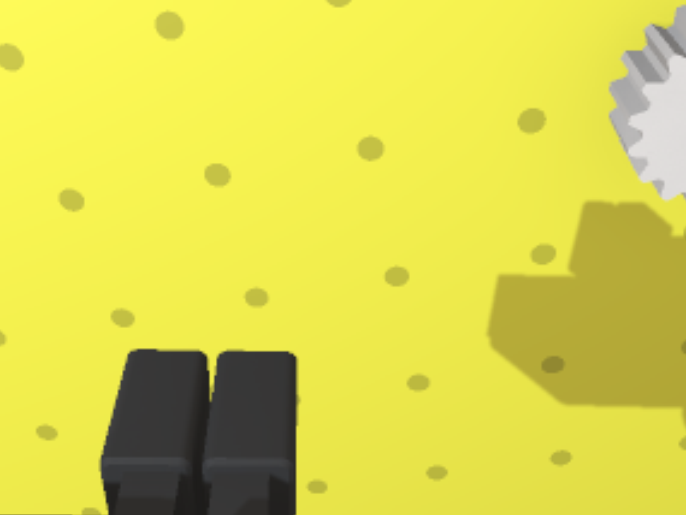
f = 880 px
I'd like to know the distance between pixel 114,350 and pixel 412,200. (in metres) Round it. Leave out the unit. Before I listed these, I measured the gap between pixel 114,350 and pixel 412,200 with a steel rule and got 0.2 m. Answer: 0.2
